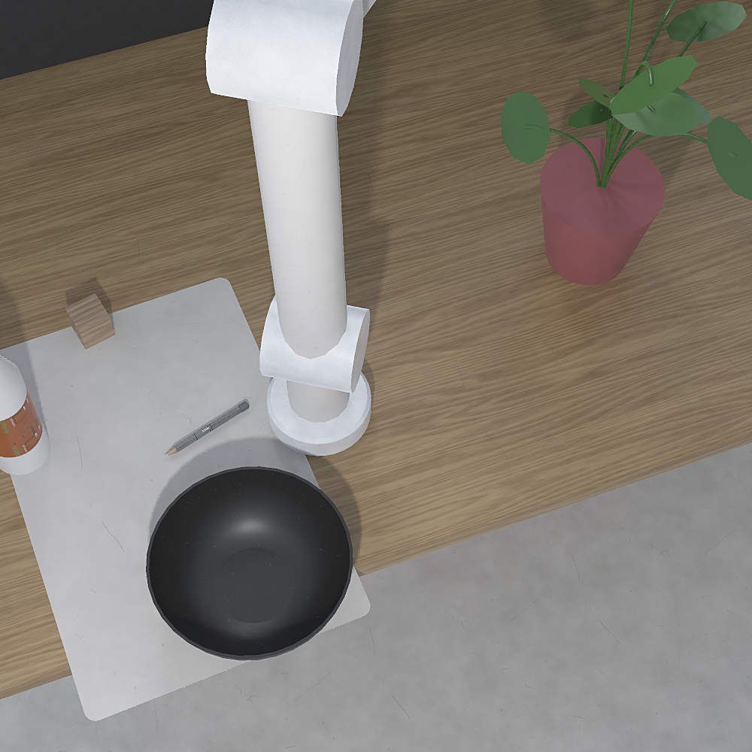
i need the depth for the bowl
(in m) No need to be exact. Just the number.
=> 1.3
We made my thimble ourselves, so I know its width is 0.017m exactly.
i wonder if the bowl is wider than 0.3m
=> no
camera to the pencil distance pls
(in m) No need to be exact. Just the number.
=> 1.4
